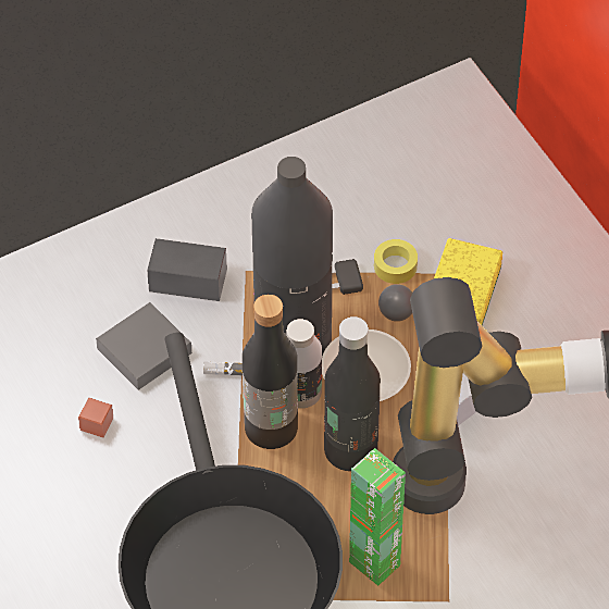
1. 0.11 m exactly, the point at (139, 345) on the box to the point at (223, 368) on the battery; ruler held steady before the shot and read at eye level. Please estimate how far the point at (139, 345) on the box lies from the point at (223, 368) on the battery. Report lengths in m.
0.11 metres
